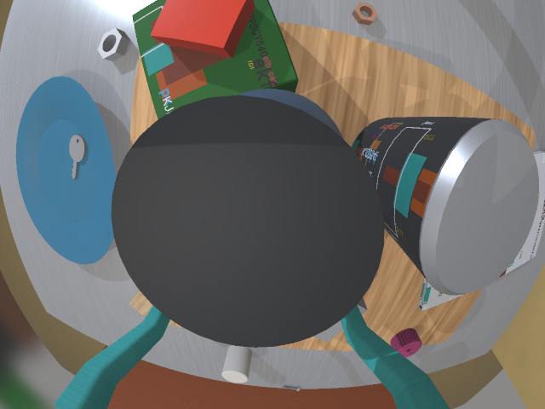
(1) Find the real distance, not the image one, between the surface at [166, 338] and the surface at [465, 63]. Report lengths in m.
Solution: 0.457
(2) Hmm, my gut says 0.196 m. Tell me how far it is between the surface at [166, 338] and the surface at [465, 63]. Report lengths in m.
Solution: 0.457
